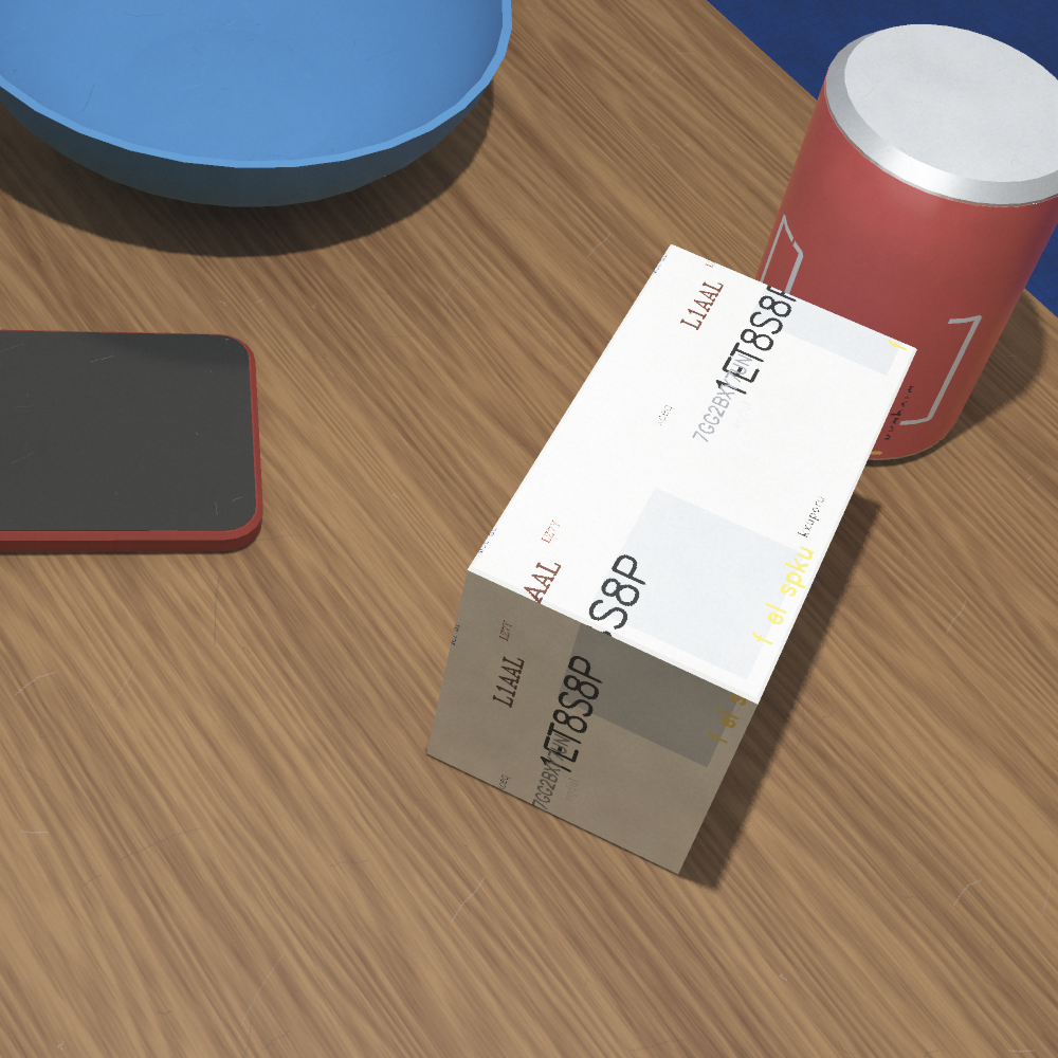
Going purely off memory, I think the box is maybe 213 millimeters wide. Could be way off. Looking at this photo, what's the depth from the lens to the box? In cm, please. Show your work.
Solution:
Actual size ≈ 7.0 cm
Edges: (521, 485), (798, 612)
Size in pixels = √((798 − 521)² + (612 − 485)²) = 305 px
Focal length ≈ 1820 px
Distance = focal length × actual size / size in pixels = 1820 × 7.0 / 305 = 41.8 cm
